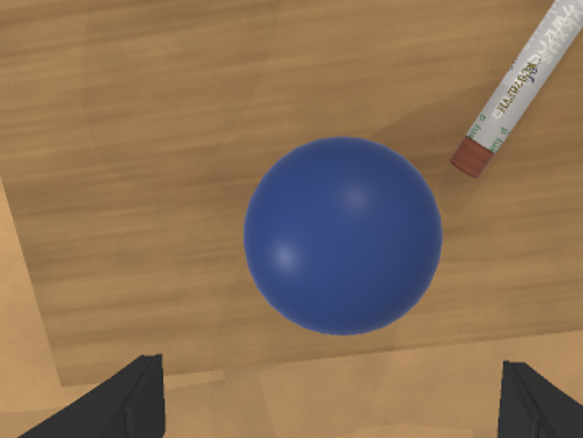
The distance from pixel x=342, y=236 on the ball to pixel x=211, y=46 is 104 mm.
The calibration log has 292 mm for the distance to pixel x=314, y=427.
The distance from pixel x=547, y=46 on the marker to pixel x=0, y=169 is 213 mm.
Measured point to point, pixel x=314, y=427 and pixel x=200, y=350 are 61 mm apart.
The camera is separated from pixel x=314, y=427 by 292 mm.
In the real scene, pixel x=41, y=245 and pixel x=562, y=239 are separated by 211 mm, point to point.
